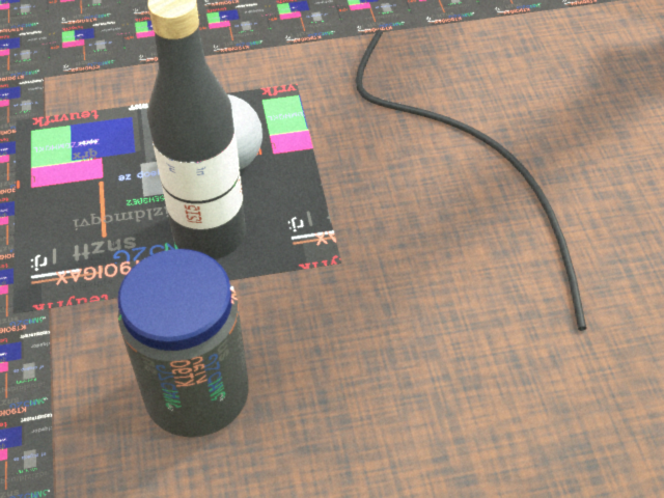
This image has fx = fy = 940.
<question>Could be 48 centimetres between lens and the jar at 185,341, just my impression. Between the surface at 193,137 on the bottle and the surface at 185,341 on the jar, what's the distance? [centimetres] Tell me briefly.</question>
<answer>Somewhere around 15.7 cm.</answer>
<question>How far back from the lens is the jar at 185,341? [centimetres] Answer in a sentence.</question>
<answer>It's 56.9 cm away.</answer>
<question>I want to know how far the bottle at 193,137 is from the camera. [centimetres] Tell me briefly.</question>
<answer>65.1 cm.</answer>
